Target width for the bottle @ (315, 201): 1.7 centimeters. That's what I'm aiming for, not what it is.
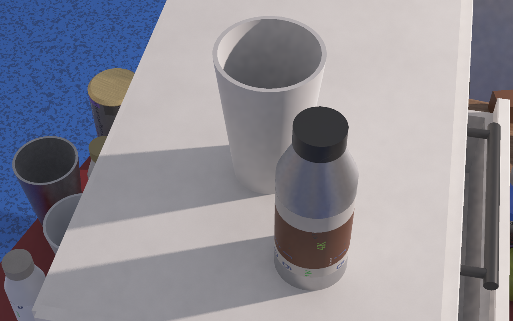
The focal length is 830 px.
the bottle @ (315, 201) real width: 4.6 centimeters
